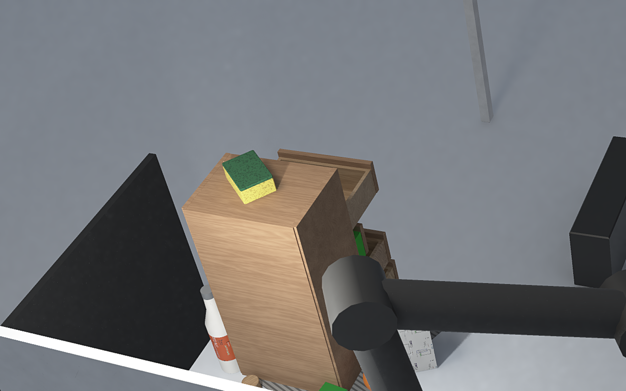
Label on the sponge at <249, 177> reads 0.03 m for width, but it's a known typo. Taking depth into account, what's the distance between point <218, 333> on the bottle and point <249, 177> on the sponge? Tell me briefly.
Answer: Straight line: 0.43 m.
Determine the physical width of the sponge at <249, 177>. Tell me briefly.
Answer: Approximately 0.08 m.
